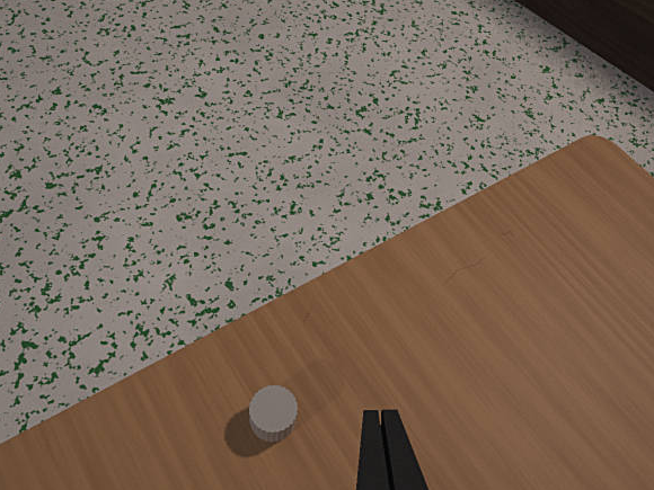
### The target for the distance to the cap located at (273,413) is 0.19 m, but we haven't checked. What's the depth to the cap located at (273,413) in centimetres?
22.6

